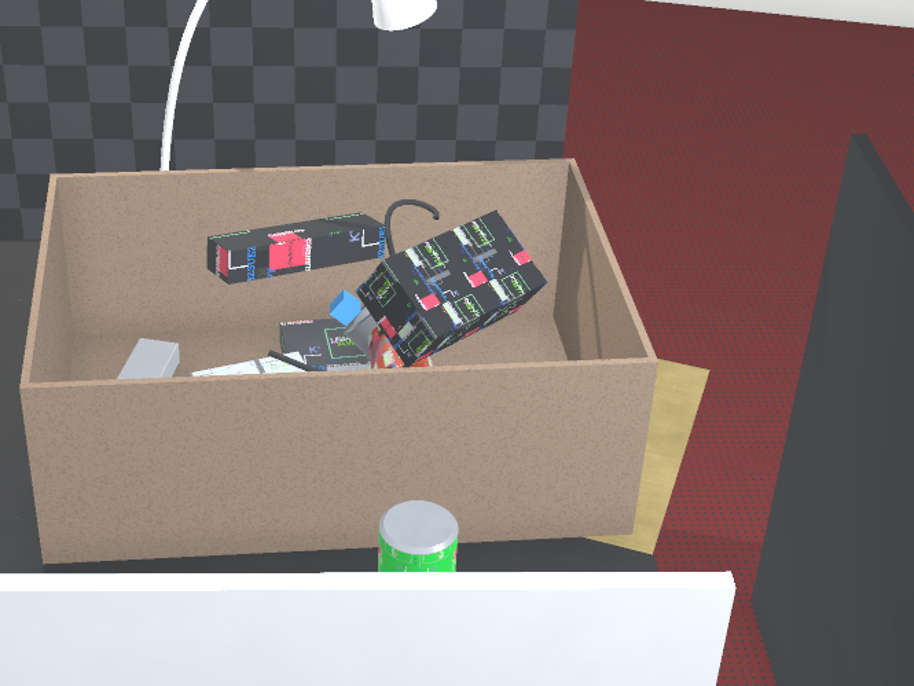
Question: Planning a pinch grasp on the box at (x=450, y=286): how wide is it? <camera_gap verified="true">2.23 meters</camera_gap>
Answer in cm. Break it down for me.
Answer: Depth ≈ 223.0 cm (given)
Opposite edges: (427, 239), (474, 332)
Size in the image = √((474 - 427)² + (332 - 239)²) = 104 px
Focal length ≈ 1580 px
Actual size = depth · size in the image / focal length = 223.0 · 104 / 1580 = 14.7 cm
